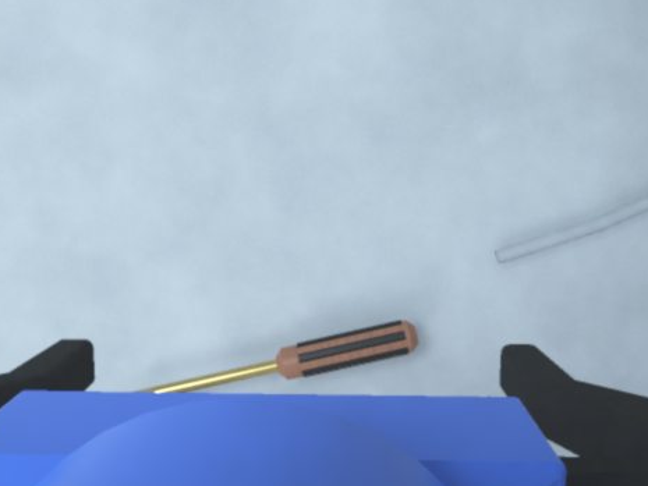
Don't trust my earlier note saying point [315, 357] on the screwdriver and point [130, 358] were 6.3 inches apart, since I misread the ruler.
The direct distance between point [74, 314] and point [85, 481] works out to 9.7 inches.
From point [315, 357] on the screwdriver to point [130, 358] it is 3.3 inches.
